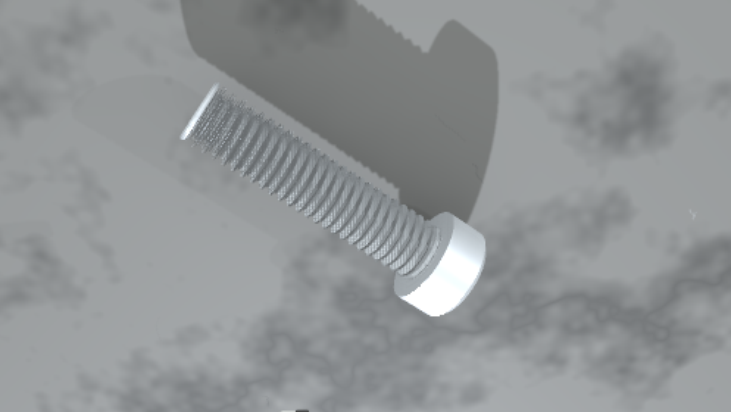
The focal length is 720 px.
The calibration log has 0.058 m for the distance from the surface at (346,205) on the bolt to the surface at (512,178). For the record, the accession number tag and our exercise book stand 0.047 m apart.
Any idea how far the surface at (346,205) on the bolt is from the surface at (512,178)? 0.058 m
